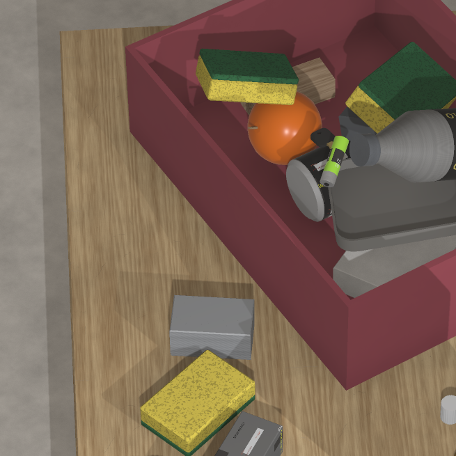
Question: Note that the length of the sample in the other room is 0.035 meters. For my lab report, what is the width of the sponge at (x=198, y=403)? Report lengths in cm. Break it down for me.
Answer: Distance ≈ 270.4 cm
Opposite edges: (175, 376), (221, 429)
Size in pixels = √((221 − 175)² + (429 − 376)²) = 70 px
Focal length ≈ 2910 px
True size = distance × size in pixels ÷ focal length = 270.4 × 70 ÷ 2910 = 6.5 cm
